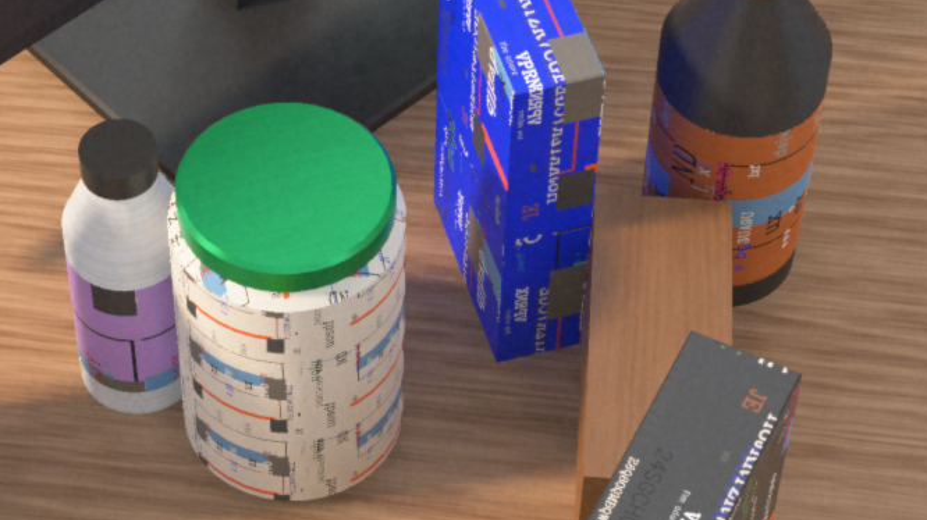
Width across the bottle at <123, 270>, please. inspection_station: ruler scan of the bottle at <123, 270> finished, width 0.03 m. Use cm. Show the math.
Real size = 3.0 cm (your figure)
No estimate is needed, so the answer is 3.0 cm.
